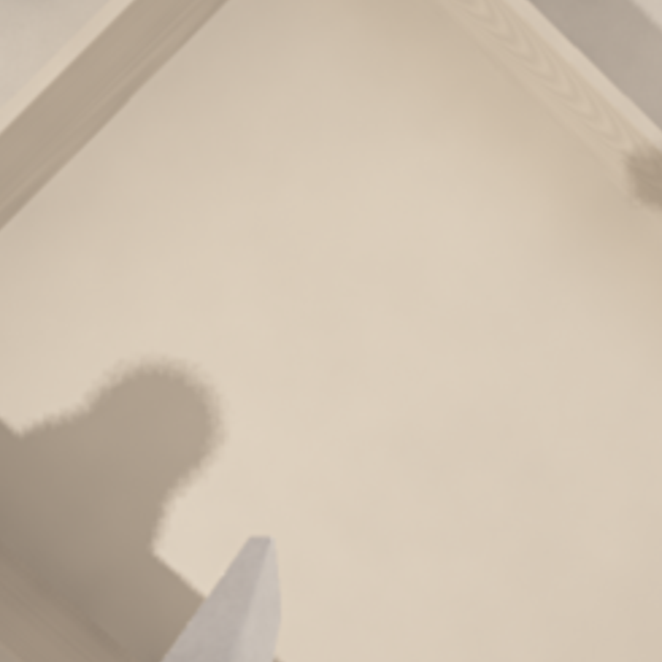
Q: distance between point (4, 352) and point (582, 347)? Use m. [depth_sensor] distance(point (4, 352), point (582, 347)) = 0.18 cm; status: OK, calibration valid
It looks closer to 0.177 m, so I'd double-check that 0.18 cm.
